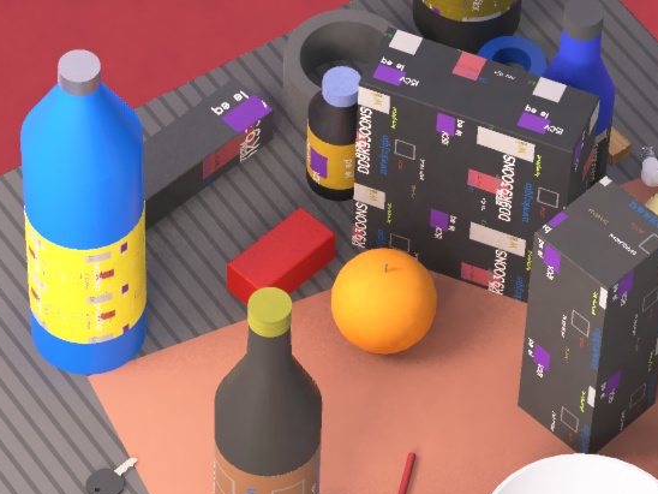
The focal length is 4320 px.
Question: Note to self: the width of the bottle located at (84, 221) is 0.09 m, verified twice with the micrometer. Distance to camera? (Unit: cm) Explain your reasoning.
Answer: True size = 9.0 cm (your figure)
Edges: (25, 214), (143, 209)
Size in pixels = √((143 − 25)² + (214 − 209)²) = 118 px
Distance from the camera = focal length × true size ÷ size in pixels = 4320 × 9.0 ÷ 118 = 329.5 cm
